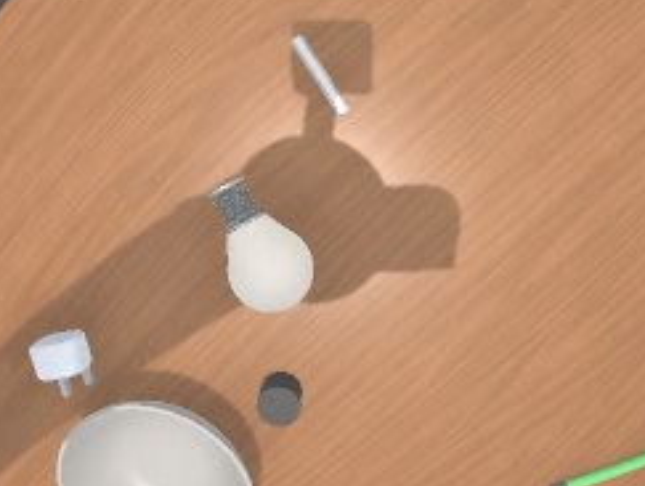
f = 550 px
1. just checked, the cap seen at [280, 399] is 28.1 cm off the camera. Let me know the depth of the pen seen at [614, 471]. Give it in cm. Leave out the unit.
30.3
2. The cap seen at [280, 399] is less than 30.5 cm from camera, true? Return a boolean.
True
